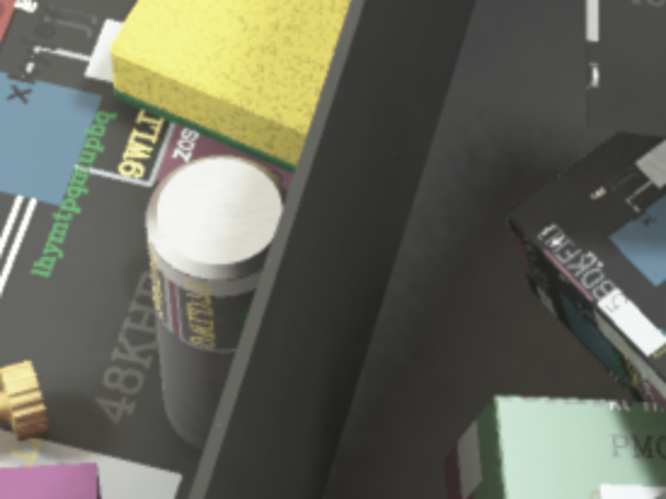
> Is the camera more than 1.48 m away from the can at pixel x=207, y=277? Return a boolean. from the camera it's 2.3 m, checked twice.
true
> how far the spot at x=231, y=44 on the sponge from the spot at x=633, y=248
0.34 m
